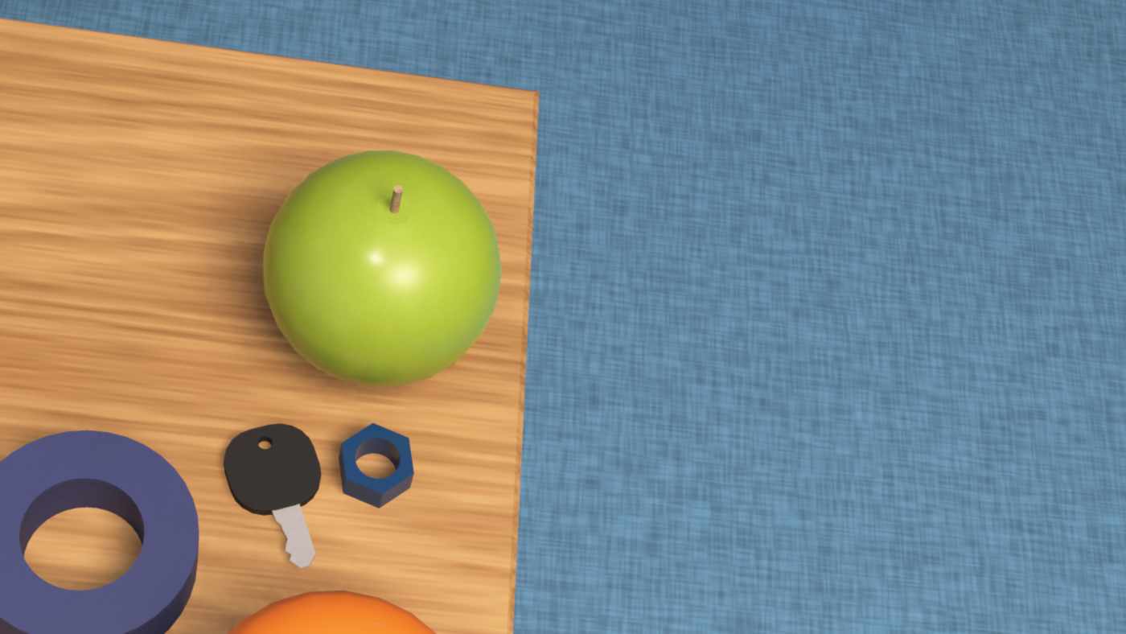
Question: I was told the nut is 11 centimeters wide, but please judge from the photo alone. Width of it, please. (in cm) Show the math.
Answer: Depth ≈ 55.2 cm
Opposite edges: (340, 450), (411, 480)
Apparent size = √((411 − 340)² + (480 − 450)²) = 77 px
Focal length ≈ 1970 px
True size = depth × apparent size ÷ focal length = 55.2 × 77 ÷ 1970 = 2.2 cm
